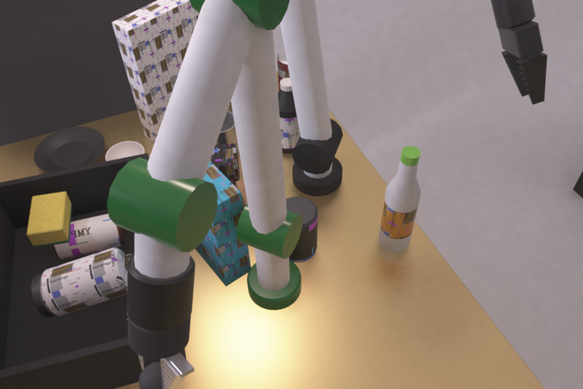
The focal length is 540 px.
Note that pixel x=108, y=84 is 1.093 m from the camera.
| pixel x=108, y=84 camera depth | 1.093 m |
